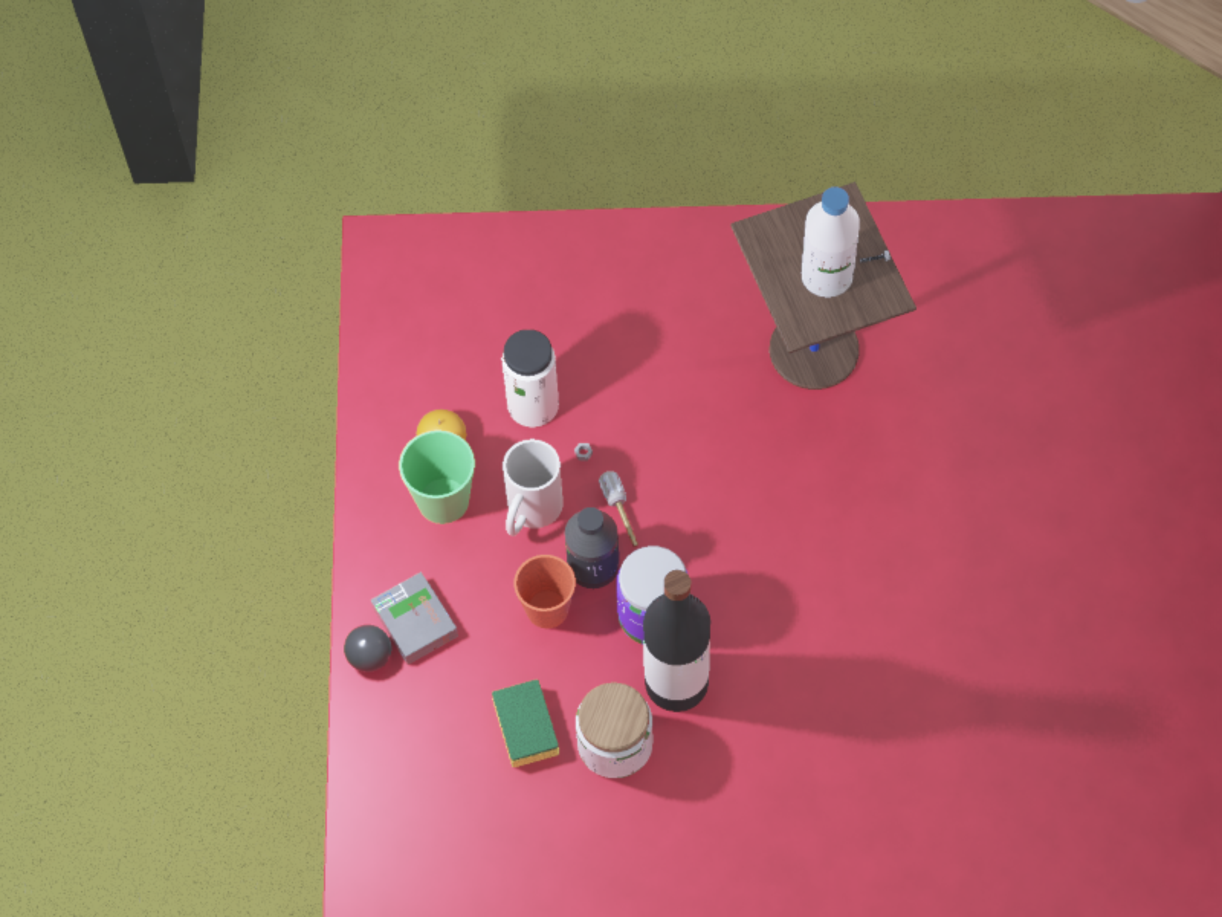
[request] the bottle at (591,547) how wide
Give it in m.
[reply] 0.06
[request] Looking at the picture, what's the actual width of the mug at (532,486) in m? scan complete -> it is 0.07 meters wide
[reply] 0.07
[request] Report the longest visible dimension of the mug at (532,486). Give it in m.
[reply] 0.12
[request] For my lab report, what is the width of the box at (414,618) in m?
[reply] 0.08
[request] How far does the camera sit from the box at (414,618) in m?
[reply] 3.4
